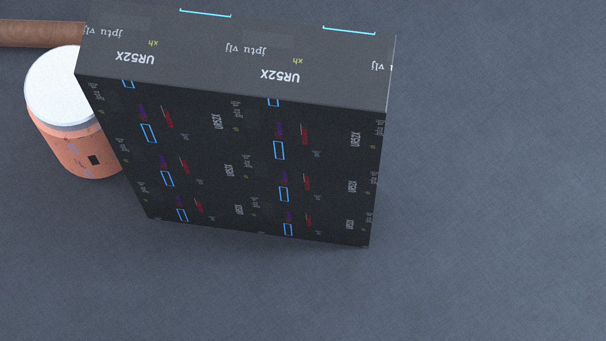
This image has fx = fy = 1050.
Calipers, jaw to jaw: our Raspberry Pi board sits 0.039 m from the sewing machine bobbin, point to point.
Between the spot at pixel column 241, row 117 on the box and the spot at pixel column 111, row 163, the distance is 0.264 m.
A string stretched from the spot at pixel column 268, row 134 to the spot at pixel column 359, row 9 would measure 0.327 m.
